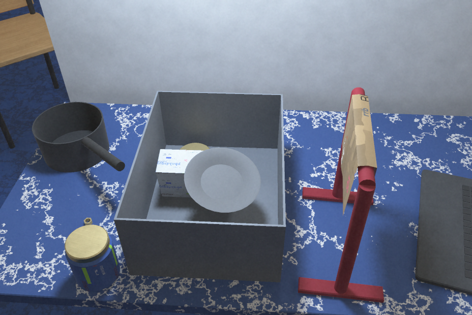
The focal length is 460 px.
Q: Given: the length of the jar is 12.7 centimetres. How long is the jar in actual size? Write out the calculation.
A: True size = 12.7 cm (as stated)
There's nothing to calculate: the length is 12.7 cm.
